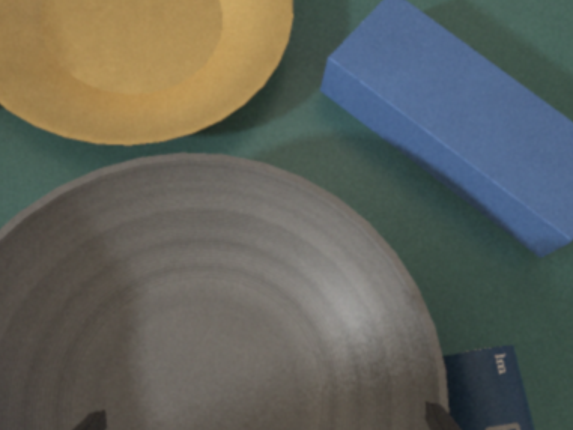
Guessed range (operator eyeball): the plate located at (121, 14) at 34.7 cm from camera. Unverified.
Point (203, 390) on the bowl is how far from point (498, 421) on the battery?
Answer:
~11.4 cm
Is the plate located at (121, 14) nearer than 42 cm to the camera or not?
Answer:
Yes
